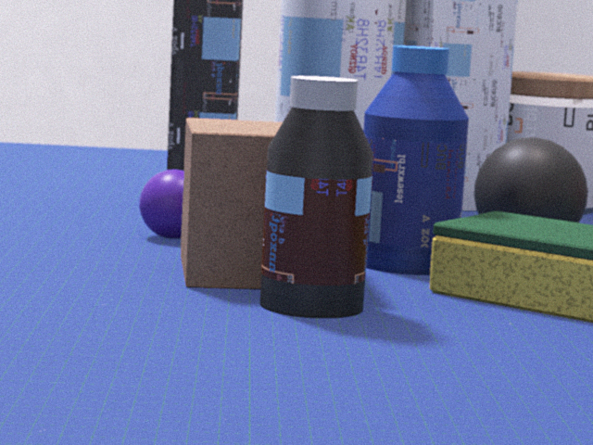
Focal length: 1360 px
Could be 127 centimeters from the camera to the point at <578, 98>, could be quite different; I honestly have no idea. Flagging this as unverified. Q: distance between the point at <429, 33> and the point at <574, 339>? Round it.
~39 centimeters

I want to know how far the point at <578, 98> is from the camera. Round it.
~96 centimeters

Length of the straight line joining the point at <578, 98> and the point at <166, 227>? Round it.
~34 centimeters

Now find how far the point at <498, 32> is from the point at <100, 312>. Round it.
~45 centimeters

